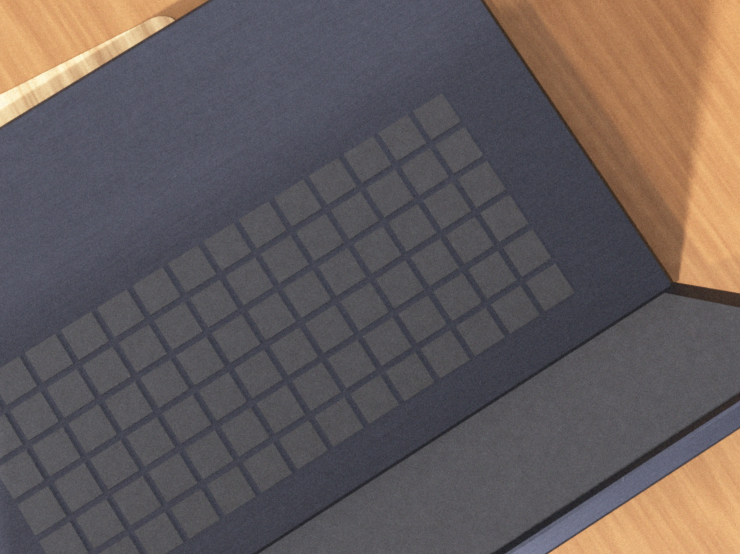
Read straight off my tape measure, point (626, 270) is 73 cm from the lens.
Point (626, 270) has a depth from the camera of 73 cm.
